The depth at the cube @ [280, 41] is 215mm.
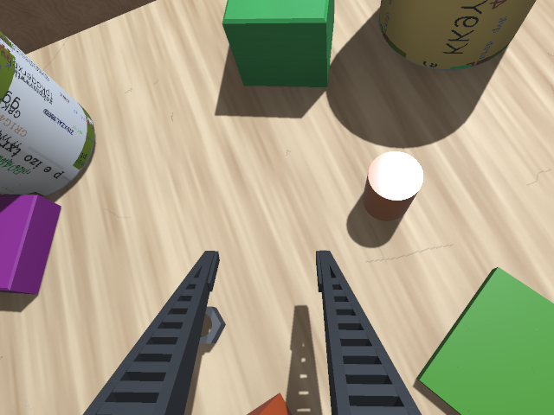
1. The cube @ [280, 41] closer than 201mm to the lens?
no
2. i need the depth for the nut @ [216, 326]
~200mm
